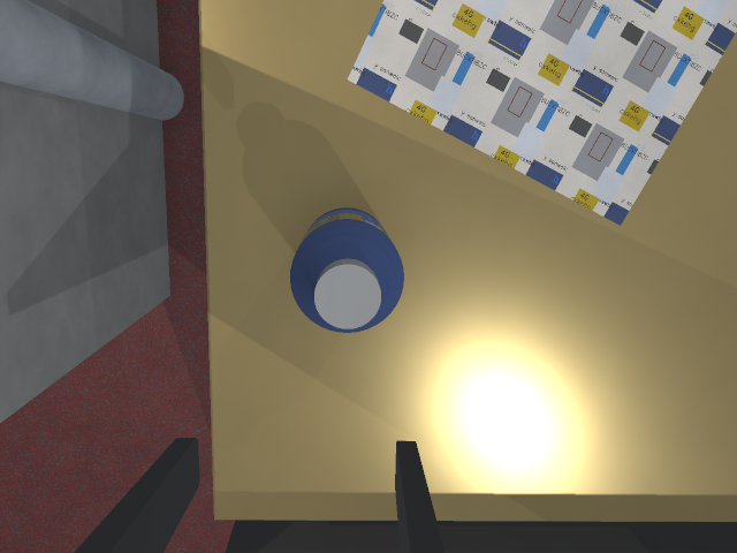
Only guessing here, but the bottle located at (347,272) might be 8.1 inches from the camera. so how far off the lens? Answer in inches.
8.6 inches
